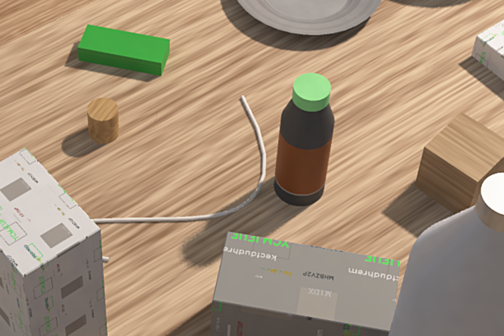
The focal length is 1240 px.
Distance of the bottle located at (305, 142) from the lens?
101 cm

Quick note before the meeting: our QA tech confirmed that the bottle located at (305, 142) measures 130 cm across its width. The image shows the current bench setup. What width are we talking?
130 cm can't be right. It looks like about 4.3 cm.

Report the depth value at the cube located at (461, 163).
103.8 cm

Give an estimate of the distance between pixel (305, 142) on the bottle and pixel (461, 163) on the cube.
13.7 cm

